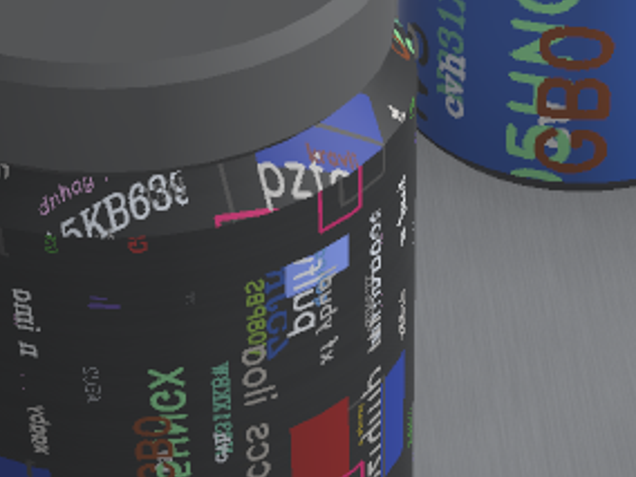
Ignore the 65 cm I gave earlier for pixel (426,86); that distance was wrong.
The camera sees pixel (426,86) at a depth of 46.7 cm.
